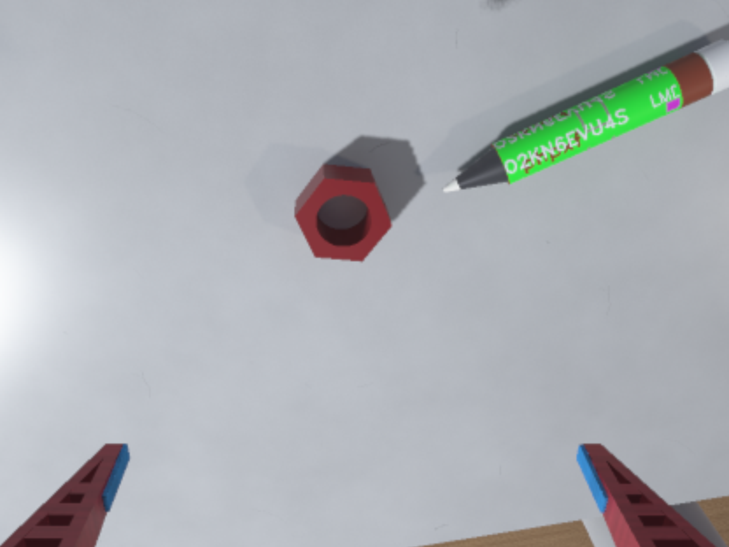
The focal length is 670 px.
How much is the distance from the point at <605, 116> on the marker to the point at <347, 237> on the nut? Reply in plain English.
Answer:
The direct distance between the point at <605, 116> on the marker and the point at <347, 237> on the nut works out to 10.3 centimeters.
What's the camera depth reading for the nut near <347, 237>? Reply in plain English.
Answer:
Measured from the camera, the nut near <347, 237> is 26.1 centimeters away.
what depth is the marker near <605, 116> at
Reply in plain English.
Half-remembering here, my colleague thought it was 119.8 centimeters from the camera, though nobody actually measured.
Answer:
Measured from the camera, the marker near <605, 116> is 24 centimeters away.
